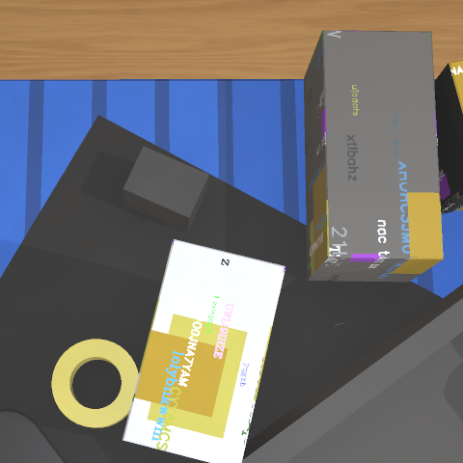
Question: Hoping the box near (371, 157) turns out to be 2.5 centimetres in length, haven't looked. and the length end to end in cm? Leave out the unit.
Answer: 15.5

